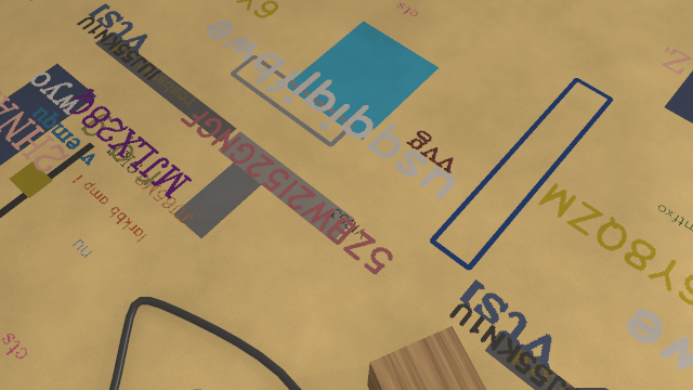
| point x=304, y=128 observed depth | 34.5cm. |
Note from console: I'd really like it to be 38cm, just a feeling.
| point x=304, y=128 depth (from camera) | 34.5cm. |
